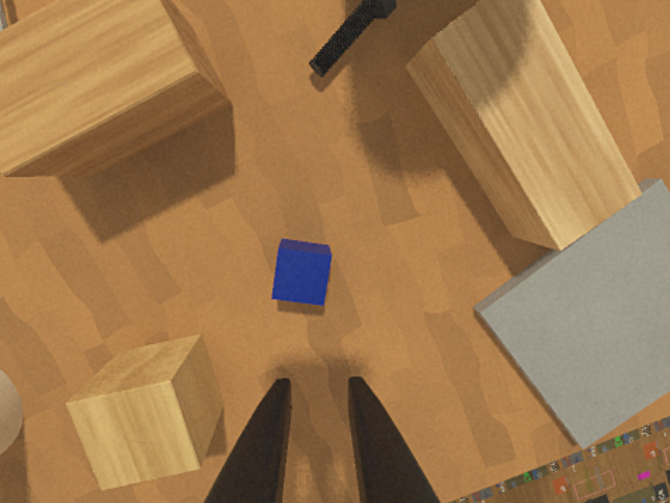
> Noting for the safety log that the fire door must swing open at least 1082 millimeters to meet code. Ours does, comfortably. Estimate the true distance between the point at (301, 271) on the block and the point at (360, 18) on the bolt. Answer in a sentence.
The distance from the point at (301, 271) on the block to the point at (360, 18) on the bolt is 99 millimeters.
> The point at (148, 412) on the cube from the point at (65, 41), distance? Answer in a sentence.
A string stretched from the point at (148, 412) on the cube to the point at (65, 41) would measure 122 millimeters.
